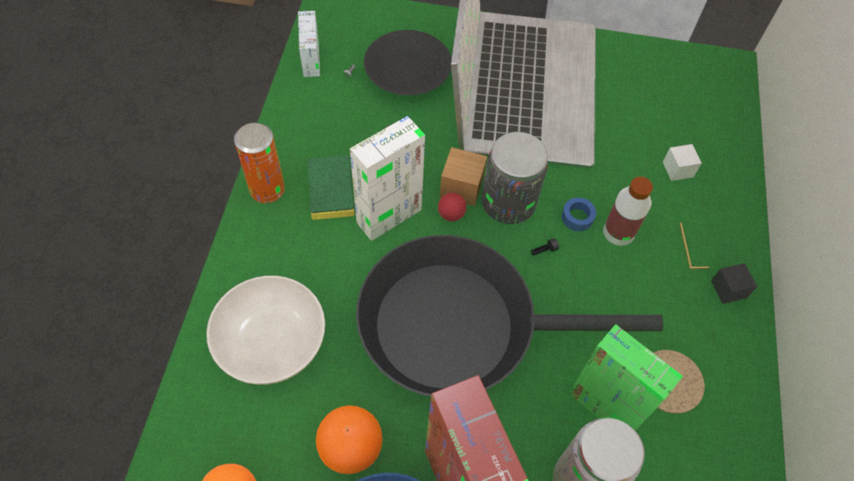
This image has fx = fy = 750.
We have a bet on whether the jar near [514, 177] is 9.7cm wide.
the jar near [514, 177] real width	8.1cm
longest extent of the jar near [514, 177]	14cm
